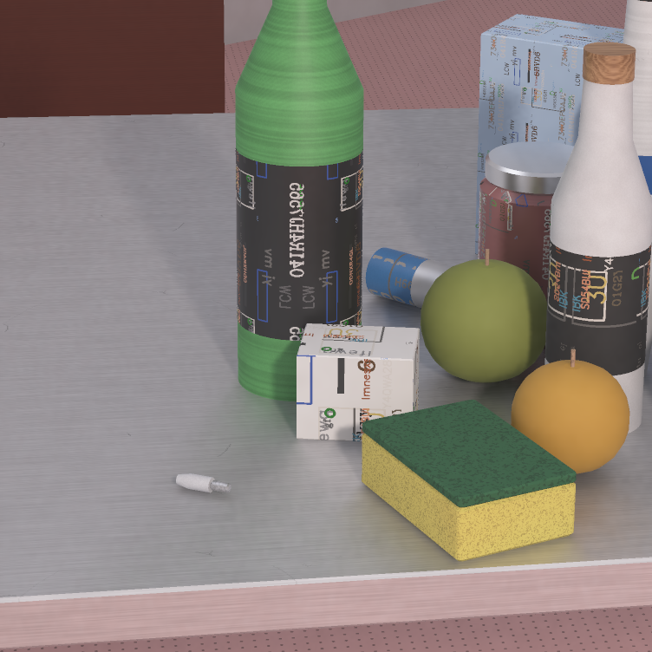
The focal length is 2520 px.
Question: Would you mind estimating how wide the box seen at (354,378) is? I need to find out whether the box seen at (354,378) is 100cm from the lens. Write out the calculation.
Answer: Depth: about 146.4 cm
Edges: (297, 381), (418, 384)
Apparent size = sqrt((418 - 297)^2 + (384 - 381)^2) = 121 px
Physical size = depth * apparent size / focal length = 146.4 * 121 / 2520 = 7.0 cm
